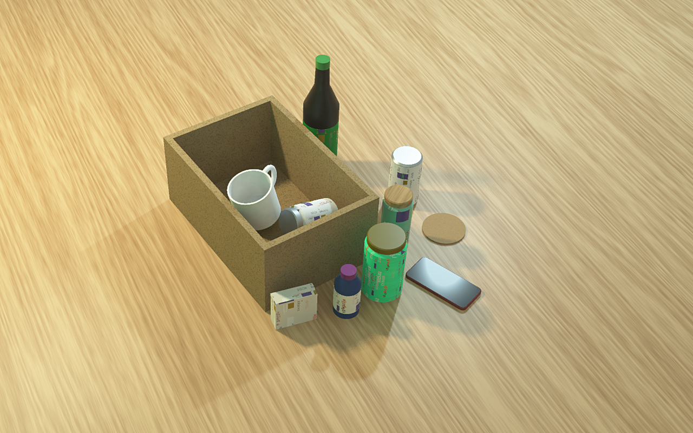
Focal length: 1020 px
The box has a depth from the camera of 1.9 meters.
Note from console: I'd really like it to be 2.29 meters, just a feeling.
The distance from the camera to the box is 1.9 meters.
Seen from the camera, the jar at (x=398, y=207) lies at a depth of 2 meters.
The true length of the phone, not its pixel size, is 0.14 meters.
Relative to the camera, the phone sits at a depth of 2.02 meters.
